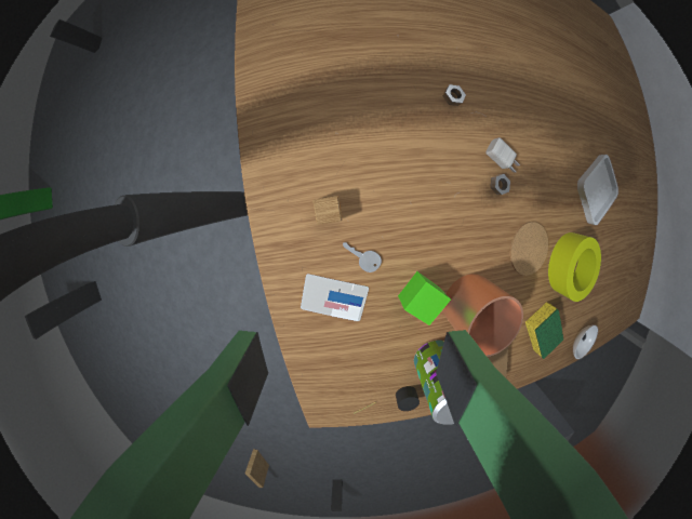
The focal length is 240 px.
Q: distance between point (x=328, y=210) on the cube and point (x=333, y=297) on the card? It's about 0.122 metres.
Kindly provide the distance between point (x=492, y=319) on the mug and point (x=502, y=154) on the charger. It comes to 0.235 metres.
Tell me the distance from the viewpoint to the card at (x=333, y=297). Roughly 0.325 metres from the viewpoint.
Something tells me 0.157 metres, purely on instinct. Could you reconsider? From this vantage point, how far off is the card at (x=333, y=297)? I'd estimate 0.325 metres.
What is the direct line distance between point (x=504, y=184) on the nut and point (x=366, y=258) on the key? Roughly 0.225 metres.
